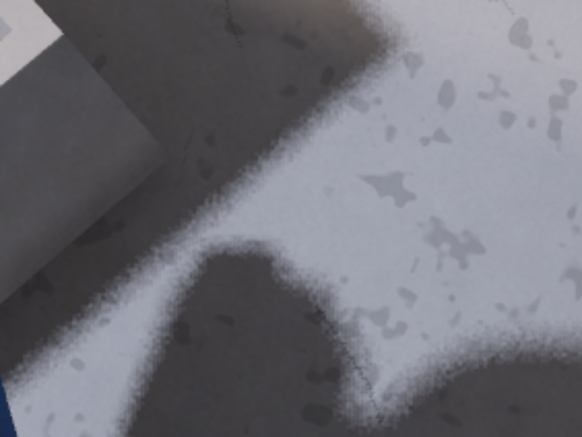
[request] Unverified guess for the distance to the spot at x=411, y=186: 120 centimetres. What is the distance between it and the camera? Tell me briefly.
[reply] About 18.8 centimetres.
